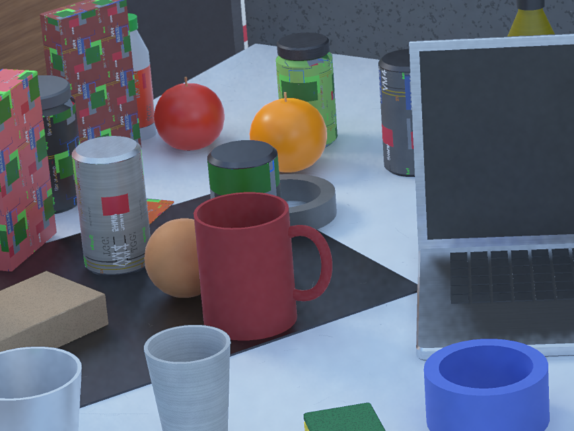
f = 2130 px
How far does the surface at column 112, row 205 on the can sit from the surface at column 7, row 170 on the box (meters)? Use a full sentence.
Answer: The segment joining the surface at column 7, row 170 on the box and the surface at column 112, row 205 on the can has a length of 0.11 m.
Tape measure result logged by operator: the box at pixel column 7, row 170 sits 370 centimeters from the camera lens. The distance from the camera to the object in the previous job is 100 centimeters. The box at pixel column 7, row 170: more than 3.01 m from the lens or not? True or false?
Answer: true
